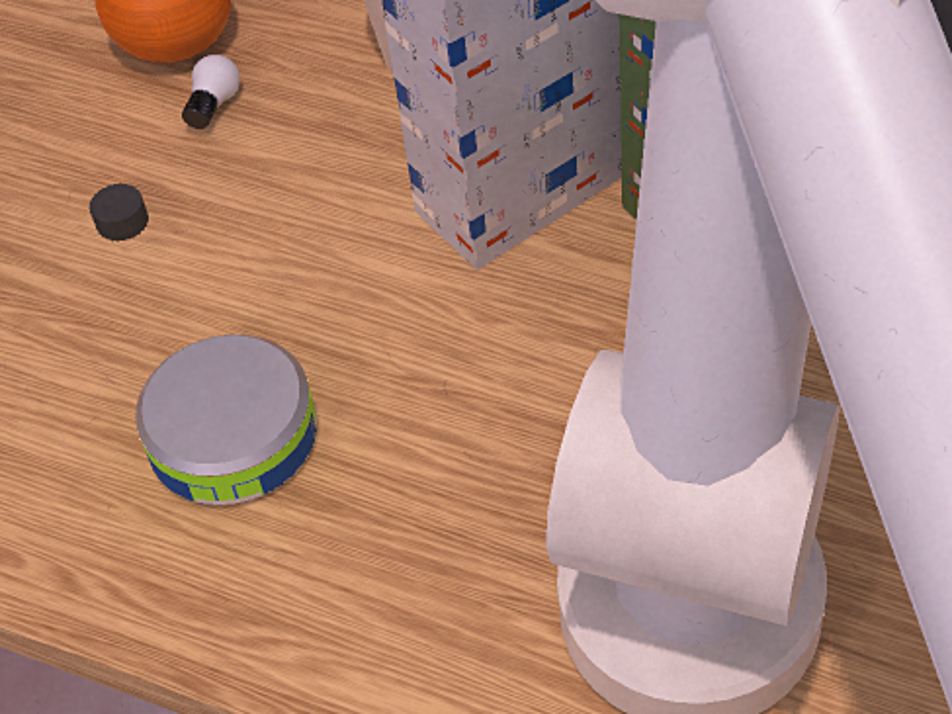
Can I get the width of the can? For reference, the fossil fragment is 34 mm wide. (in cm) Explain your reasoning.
Distance: about 82.3 cm
Opposite edges: (145, 447), (310, 392)
Size in pixels = sqrt((310 - 145)^2 + (447 - 392)^2) = 174 px
Focal length: about 1690 px
Physical size = distance * size in pixels / focal length = 82.3 * 174 / 1690 = 8.5 cm
